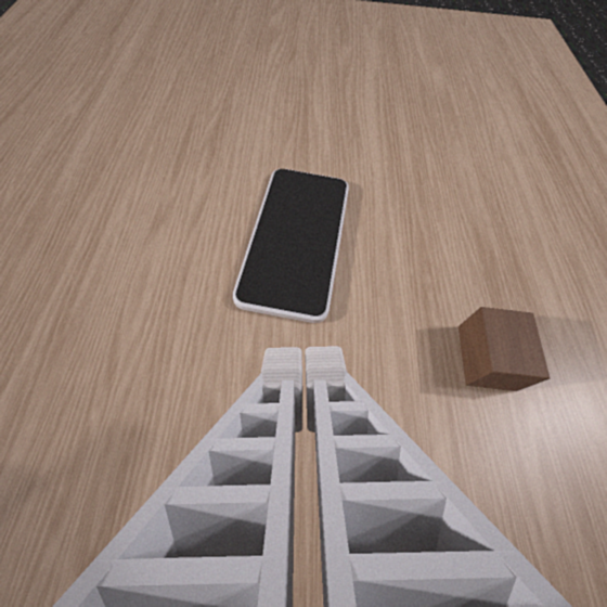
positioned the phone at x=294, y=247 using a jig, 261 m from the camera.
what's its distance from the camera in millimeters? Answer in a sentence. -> It looks closer to 261 mm, so I'd double-check that 261 m.
